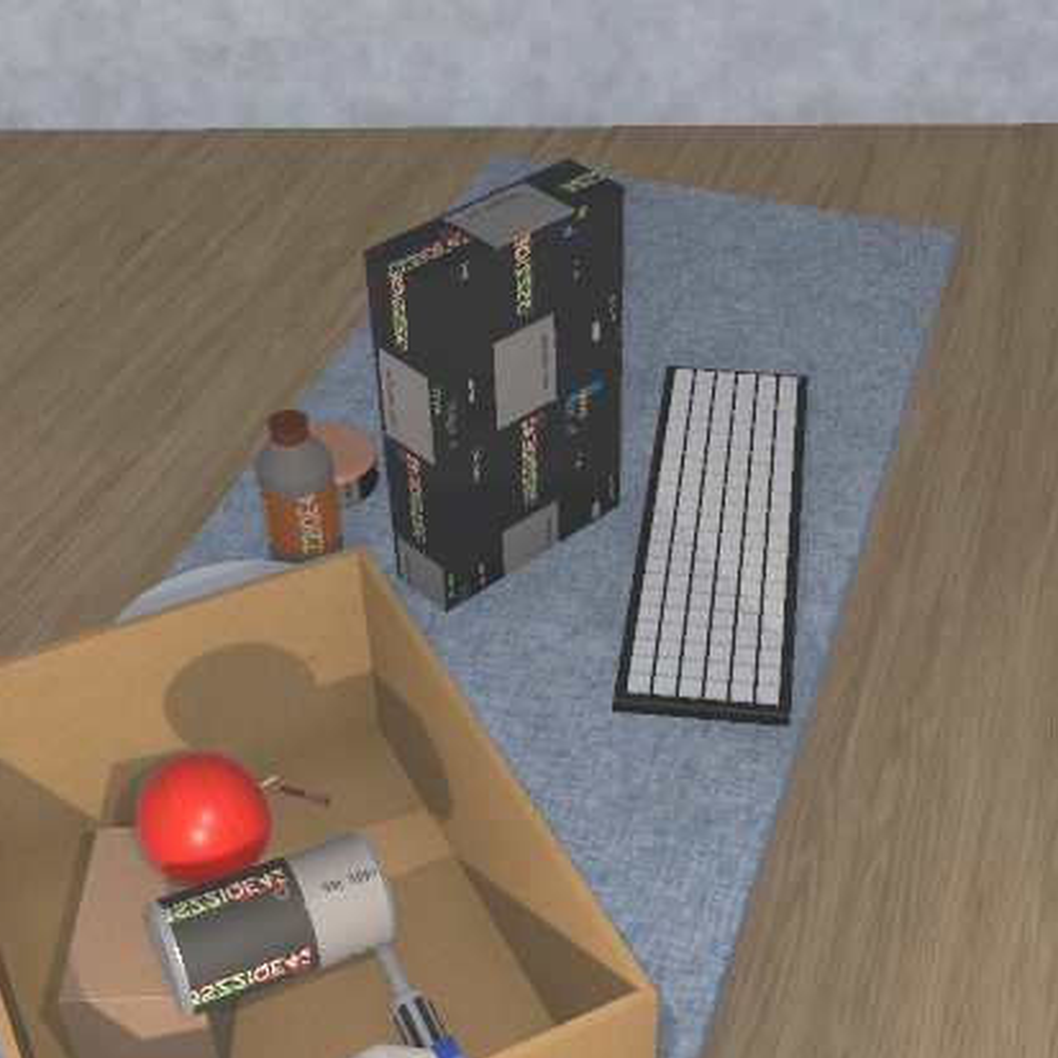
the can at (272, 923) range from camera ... 91 centimeters
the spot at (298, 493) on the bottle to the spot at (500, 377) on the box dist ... 20 centimeters
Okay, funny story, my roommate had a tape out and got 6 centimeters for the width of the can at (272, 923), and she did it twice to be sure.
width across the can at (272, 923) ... 6 centimeters
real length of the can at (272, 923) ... 12 centimeters
